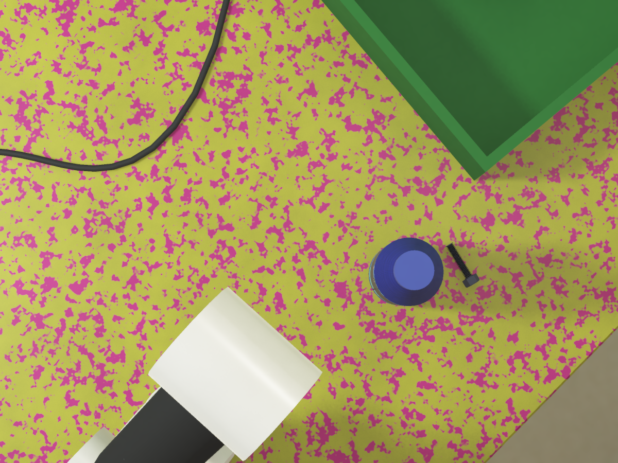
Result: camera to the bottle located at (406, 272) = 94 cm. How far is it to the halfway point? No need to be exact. 47 cm
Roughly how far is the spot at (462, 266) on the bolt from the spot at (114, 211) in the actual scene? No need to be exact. 31 cm
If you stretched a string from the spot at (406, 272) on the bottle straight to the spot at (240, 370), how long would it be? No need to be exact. 29 cm
